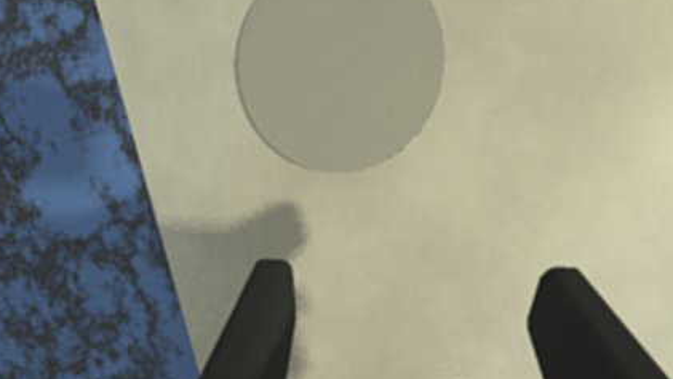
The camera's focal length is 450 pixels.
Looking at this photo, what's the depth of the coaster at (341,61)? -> It's roughly 186 mm from the lens.
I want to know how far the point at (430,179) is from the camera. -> Somewhere near 184 mm.
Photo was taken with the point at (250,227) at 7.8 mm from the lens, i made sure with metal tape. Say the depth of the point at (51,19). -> Somewhere near 231 mm.
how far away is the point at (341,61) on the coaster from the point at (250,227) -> My estimate is 85 mm.
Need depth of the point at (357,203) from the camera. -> I'd say 194 mm.
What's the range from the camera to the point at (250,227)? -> About 211 mm, going by the photo. Is 7.8 mm a typo?
